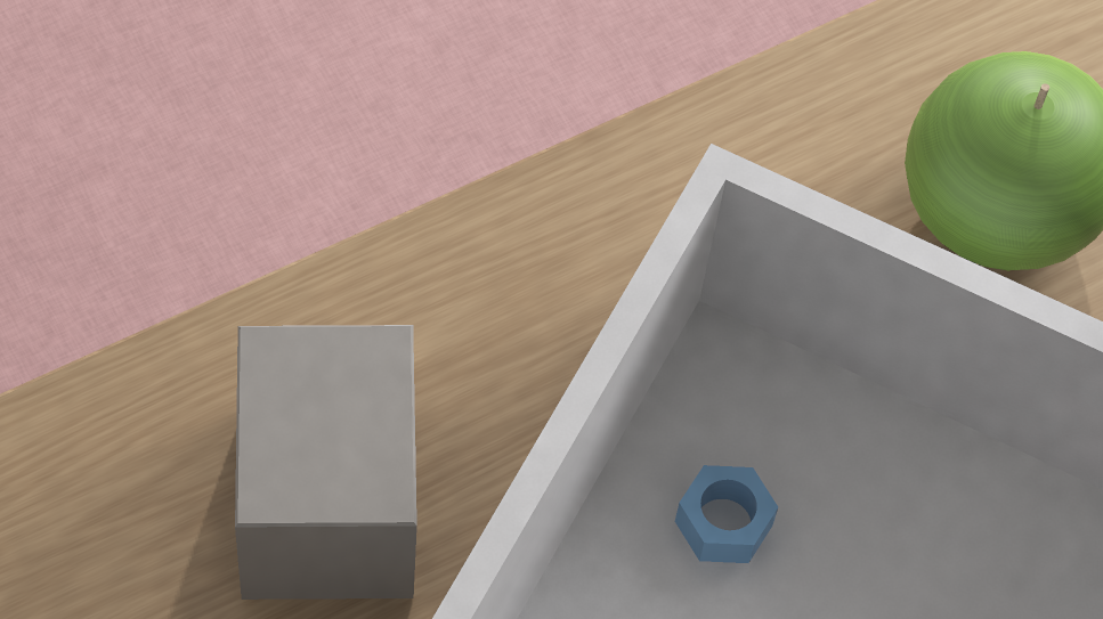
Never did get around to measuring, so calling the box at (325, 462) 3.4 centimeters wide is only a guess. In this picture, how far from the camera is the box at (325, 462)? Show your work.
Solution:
Actual size ≈ 5.1 cm
Endpoints: (237, 463), (415, 461)
Size in pixels = √((415 - 237)² + (463 - 461)²) = 178 px
Focal length ≈ 2840 px
Depth = focal length · actual size / size in pixels = 2840 · 5.1 / 178 = 81.4 cm
